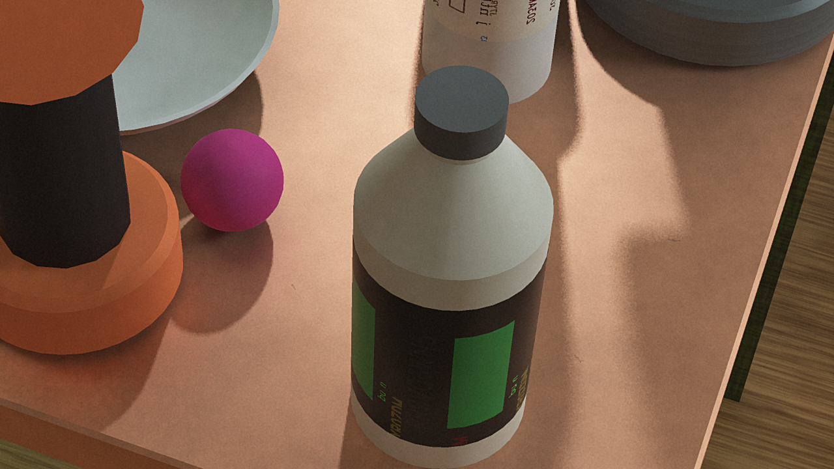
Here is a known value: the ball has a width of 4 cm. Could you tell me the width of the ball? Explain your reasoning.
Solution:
Real span ≈ 4.0 cm (as stated)
There's nothing to calculate: the width is 4.0 cm.
